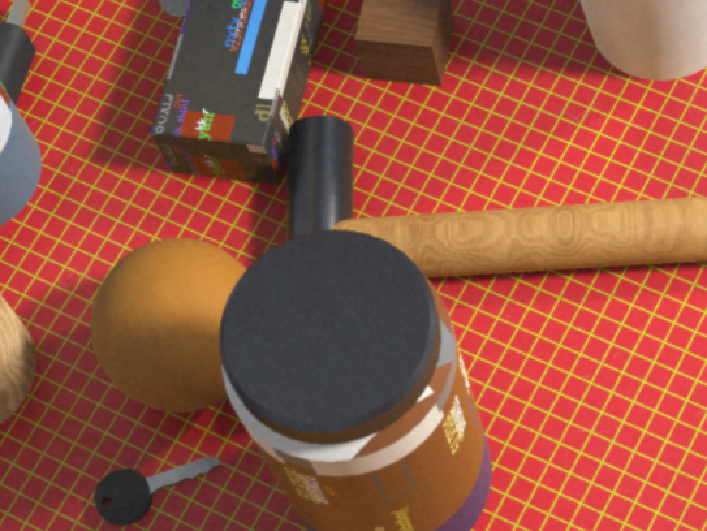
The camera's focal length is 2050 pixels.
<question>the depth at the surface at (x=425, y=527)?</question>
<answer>~72.9 cm.</answer>
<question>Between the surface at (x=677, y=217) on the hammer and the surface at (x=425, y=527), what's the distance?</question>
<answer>~15.9 cm.</answer>
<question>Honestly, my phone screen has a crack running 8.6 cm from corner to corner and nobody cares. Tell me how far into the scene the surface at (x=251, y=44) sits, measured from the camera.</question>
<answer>~83.7 cm.</answer>
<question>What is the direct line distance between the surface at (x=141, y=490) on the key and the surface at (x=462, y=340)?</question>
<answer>~13.7 cm.</answer>
